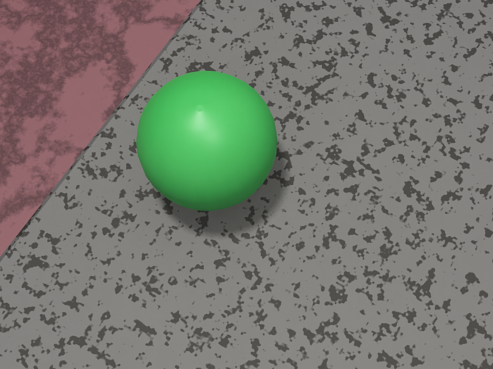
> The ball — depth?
25 cm
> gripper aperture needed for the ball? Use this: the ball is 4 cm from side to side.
4 cm
